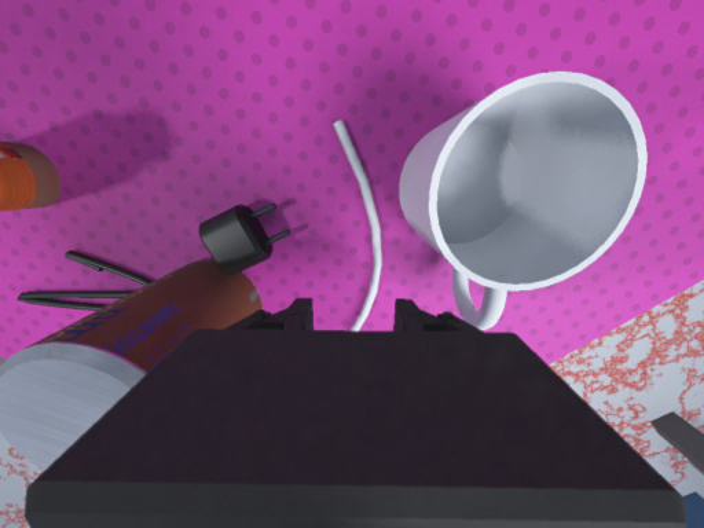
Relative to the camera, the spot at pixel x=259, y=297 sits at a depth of 19.9cm.
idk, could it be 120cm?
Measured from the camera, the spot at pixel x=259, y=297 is 19.9cm away.
